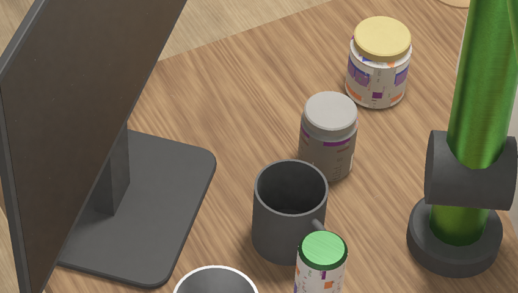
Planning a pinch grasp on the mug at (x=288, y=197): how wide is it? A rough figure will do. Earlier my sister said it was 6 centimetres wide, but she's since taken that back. 8 centimetres
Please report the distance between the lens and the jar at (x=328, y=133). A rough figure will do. 158 centimetres
